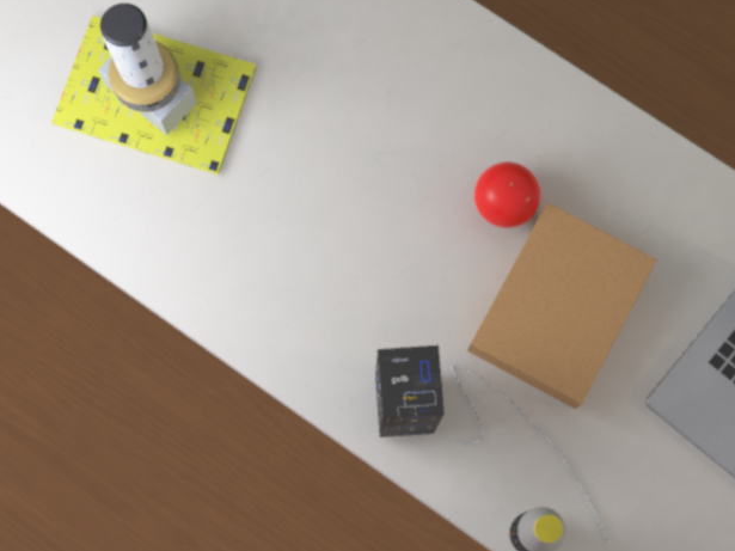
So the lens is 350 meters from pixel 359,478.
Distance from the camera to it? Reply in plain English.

That 350 meters doesn't fit this picture. I'd estimate 2.35 meters.

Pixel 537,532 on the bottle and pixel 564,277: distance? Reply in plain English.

It comes to 0.33 meters.

